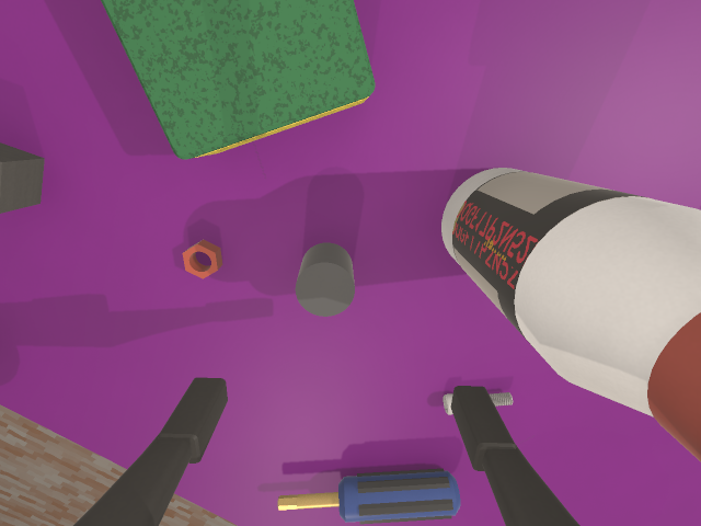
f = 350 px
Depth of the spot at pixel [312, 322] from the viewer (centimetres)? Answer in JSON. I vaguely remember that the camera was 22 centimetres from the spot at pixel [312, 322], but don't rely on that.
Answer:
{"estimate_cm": 15.9}
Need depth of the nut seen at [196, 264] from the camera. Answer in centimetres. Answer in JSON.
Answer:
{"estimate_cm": 14.4}
